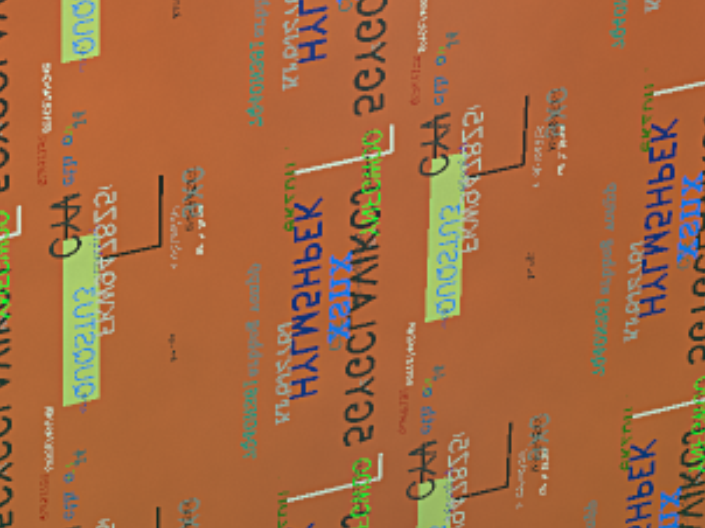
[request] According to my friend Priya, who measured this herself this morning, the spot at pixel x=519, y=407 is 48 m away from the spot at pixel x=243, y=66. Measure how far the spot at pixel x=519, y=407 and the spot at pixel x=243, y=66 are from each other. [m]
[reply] That 48 m doesn't fit this picture. I'd estimate 0.16 m.
